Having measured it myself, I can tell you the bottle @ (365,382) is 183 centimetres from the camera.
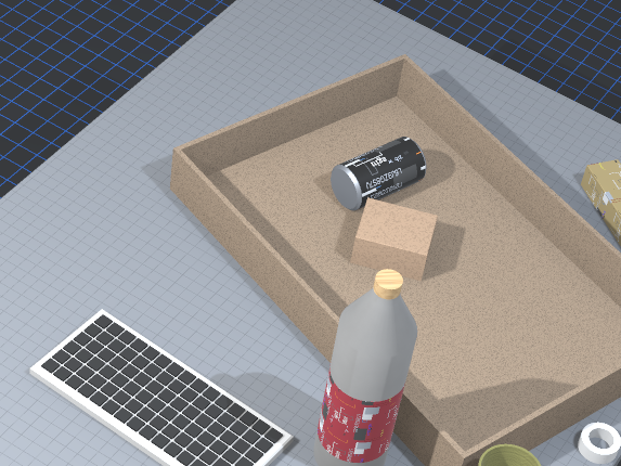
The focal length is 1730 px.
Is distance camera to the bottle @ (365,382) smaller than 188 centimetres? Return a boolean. True
